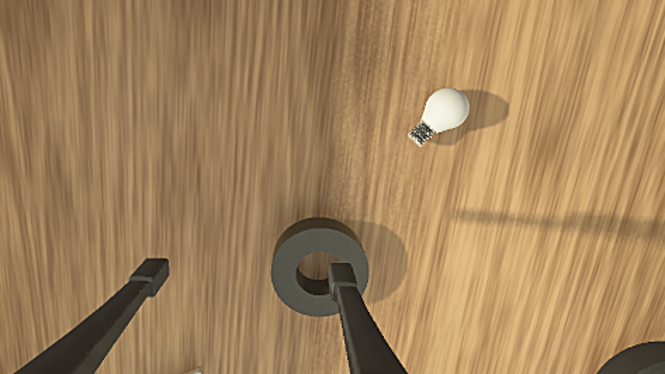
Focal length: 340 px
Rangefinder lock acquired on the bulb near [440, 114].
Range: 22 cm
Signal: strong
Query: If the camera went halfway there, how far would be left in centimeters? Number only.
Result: 11
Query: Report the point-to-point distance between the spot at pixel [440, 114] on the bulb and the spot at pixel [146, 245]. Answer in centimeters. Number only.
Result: 22.8
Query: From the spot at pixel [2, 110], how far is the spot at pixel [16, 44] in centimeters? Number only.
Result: 4.7
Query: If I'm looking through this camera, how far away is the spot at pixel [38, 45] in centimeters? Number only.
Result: 20.2
